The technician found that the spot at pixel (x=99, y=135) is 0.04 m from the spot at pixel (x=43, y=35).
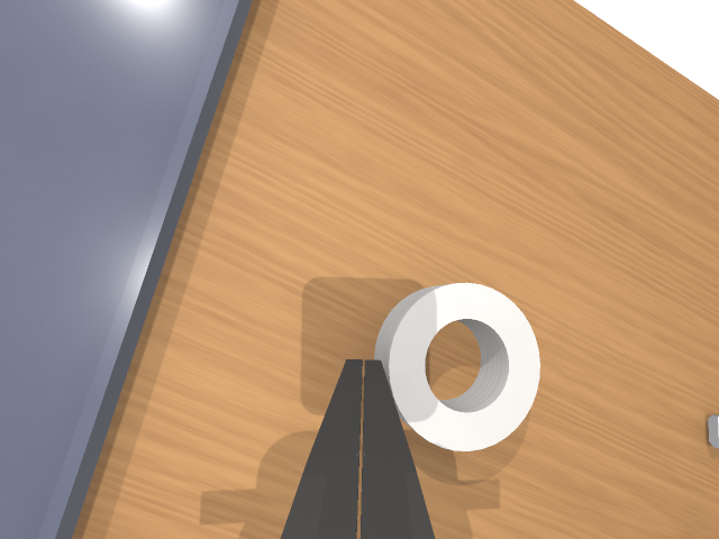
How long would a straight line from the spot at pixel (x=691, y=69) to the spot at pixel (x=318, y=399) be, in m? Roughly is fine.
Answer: A straight line from the spot at pixel (x=691, y=69) to the spot at pixel (x=318, y=399) would be 0.26 m long.
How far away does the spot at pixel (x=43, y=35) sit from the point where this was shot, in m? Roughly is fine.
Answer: Relative to the camera, the spot at pixel (x=43, y=35) sits at a depth of 0.14 m.
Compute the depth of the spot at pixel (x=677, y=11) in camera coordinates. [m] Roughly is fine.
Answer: The spot at pixel (x=677, y=11) sits 0.21 m from the camera.
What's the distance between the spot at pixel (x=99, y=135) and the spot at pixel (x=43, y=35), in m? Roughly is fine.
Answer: The straight-line distance between the spot at pixel (x=99, y=135) and the spot at pixel (x=43, y=35) is 0.04 m.
